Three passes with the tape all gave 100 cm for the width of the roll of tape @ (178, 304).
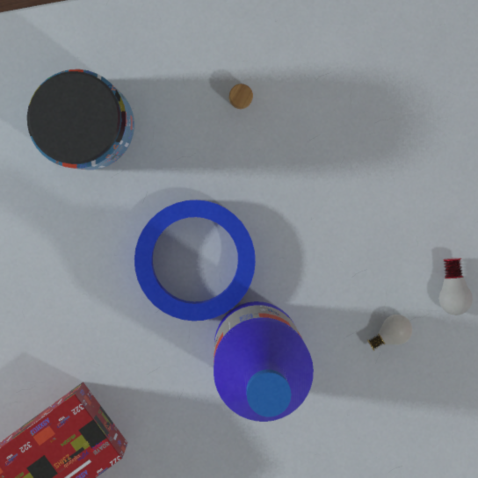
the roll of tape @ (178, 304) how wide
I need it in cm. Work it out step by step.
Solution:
100 cm can't be right, so I'll go by the picture.
Depth ≈ 120.9 cm
Endpoints: (134, 260), (255, 260)
Size in the image = 255 - 134 = 121 px
Focal length ≈ 1380 px
Real size = depth * size in the image / focal length = 120.9 * 121 / 1380 = 10.6 cm
